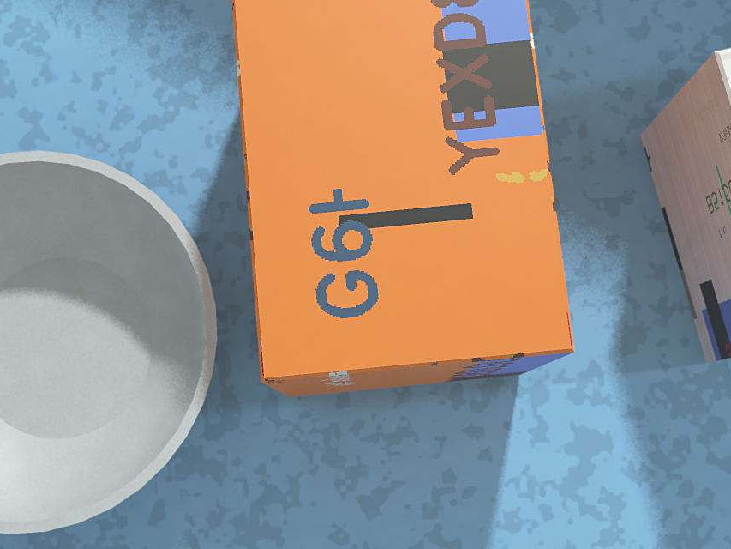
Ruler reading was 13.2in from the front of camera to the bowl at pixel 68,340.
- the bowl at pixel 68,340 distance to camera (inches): 13.2
